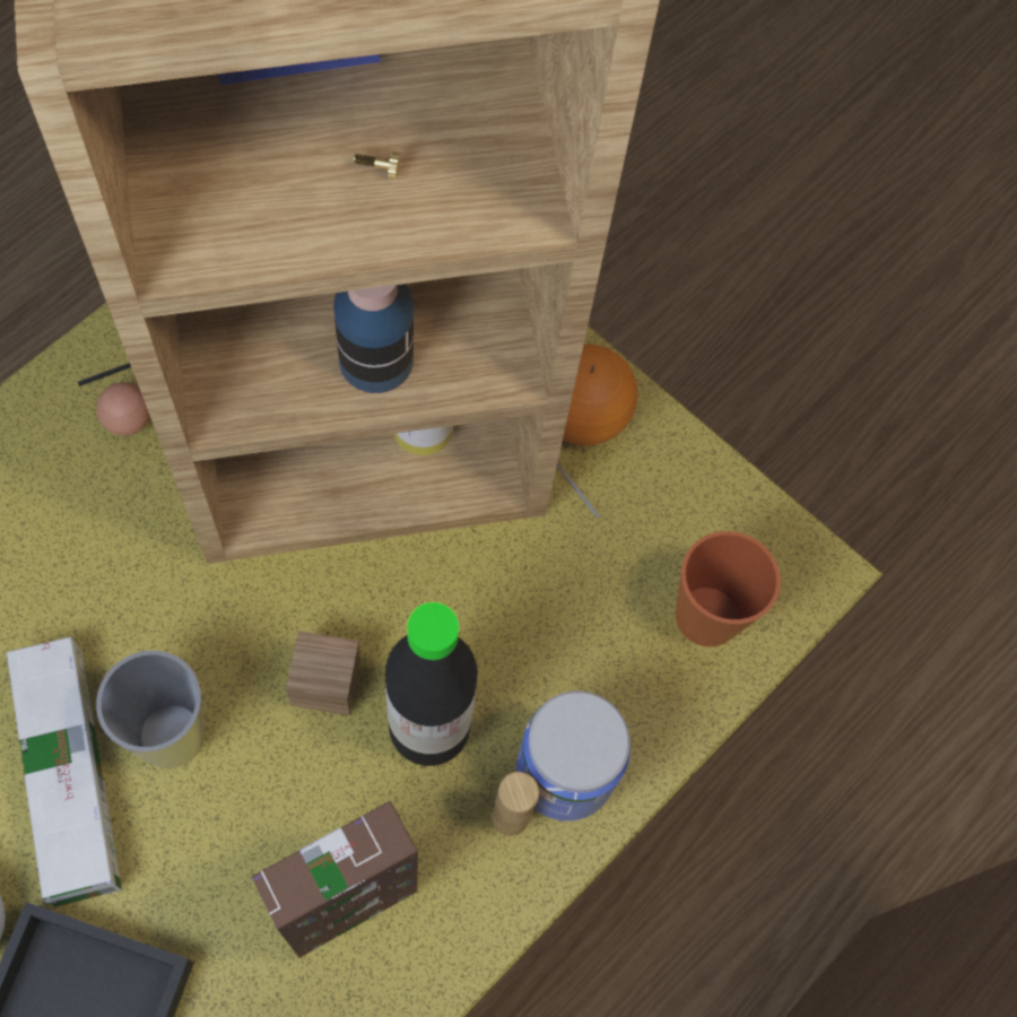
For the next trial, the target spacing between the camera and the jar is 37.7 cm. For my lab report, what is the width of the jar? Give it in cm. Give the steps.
Distance from the camera: about 91.4 cm
Opposite edges: (522, 739), (623, 772)
Span in the image = sqrt((623 - 522)^2 + (772 - 739)^2) = 106 px
Focal length: about 1390 px
True span = distance from the camera * span in the image / focal length = 91.4 * 106 / 1390 = 7.0 cm
